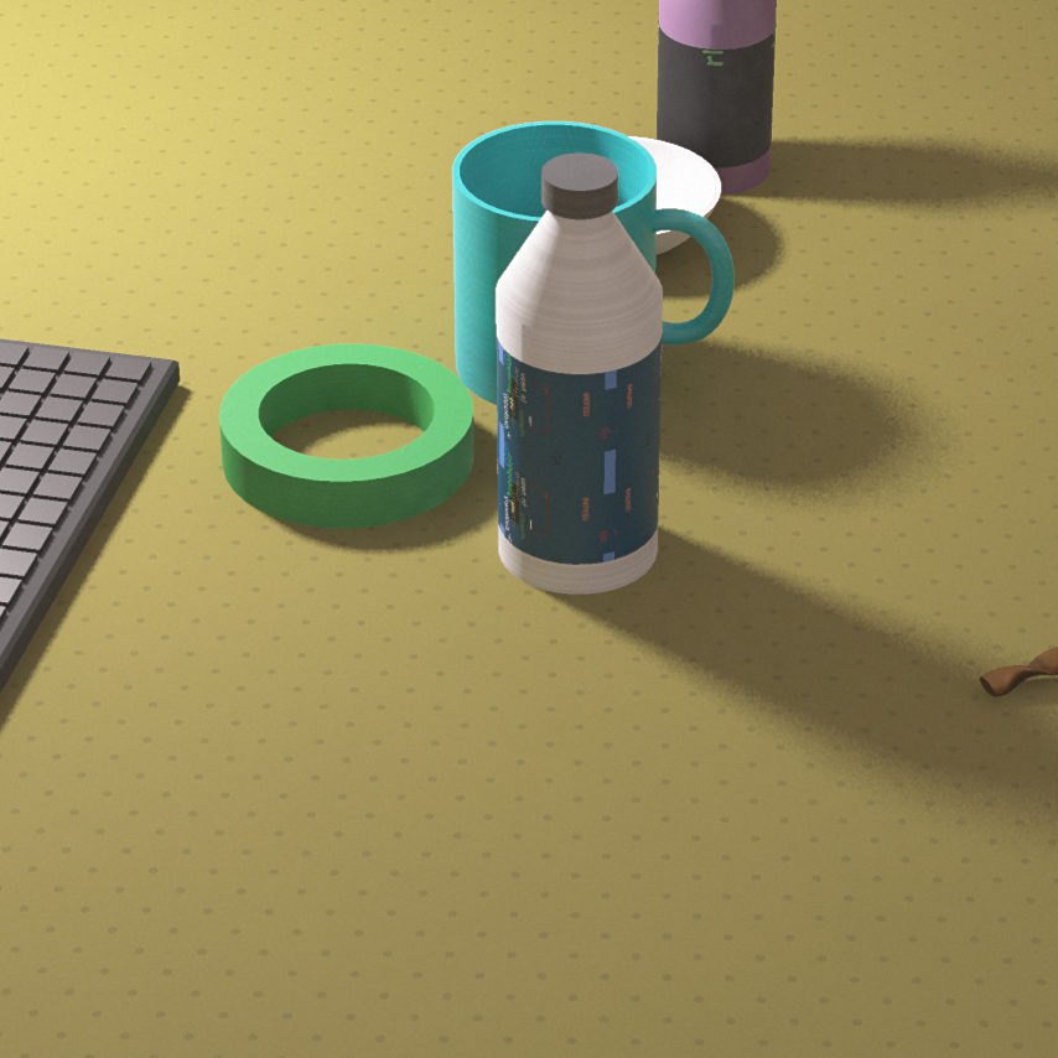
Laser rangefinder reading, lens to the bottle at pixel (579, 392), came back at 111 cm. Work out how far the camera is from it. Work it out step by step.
Distance from the camera = 111.0 cm, as given
No estimate is needed, so the answer is 111.0 cm.
